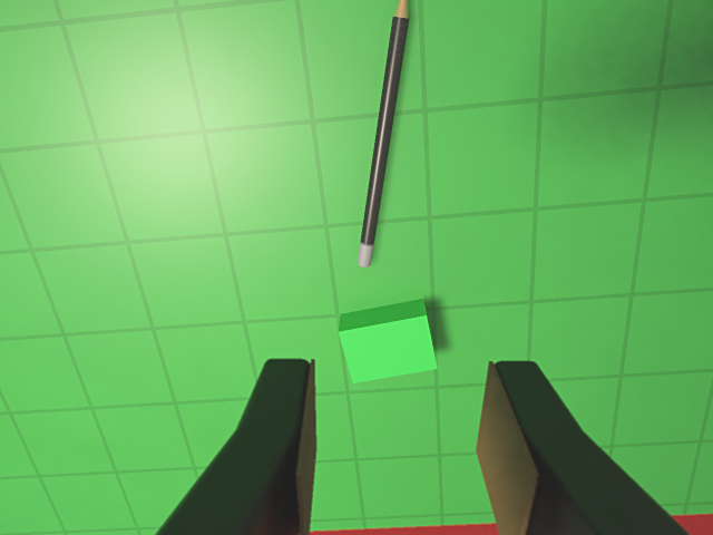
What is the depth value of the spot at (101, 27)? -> about 10 inches
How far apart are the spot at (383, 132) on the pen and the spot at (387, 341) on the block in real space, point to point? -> about 5 inches
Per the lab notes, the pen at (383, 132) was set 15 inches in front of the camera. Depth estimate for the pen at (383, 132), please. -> 15 inches
